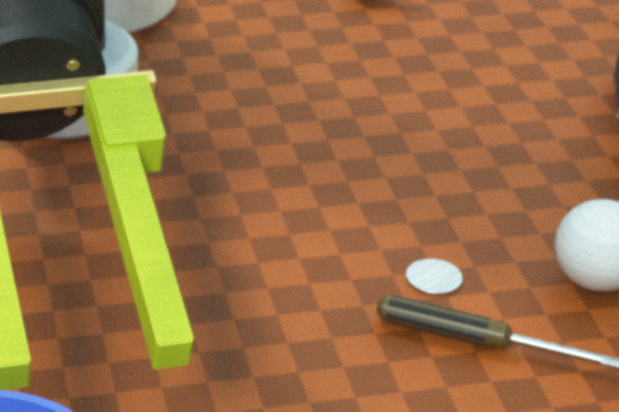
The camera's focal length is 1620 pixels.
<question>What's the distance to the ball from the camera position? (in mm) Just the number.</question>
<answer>683</answer>
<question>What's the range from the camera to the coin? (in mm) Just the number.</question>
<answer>711</answer>
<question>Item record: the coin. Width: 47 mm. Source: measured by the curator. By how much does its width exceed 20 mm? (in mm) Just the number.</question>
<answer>27</answer>
